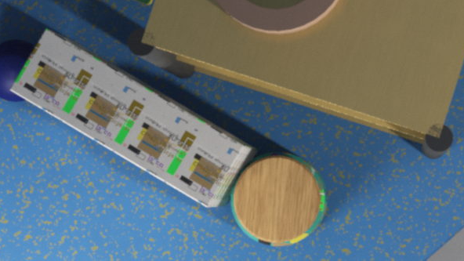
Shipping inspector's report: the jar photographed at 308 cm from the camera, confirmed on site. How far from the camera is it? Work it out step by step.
Distance ≈ 308.0 cm, as given
So the depth is 308.0 cm.
